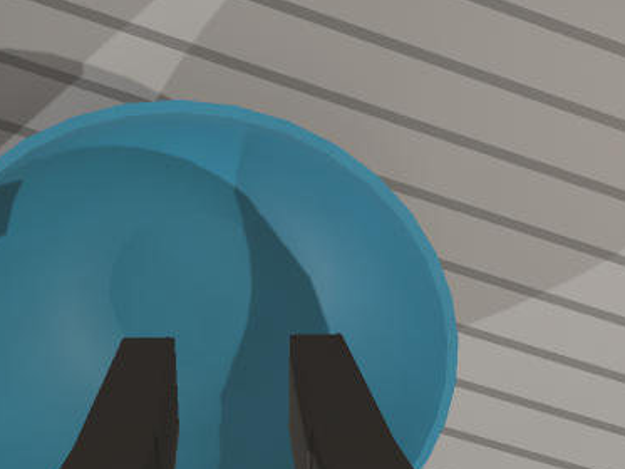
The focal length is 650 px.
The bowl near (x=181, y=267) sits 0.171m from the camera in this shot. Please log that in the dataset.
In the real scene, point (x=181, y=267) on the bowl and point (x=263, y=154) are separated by 0.043m, point to point.
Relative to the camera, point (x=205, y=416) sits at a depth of 0.181m.
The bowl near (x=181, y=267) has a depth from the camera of 0.171m.
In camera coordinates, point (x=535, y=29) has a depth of 0.164m.
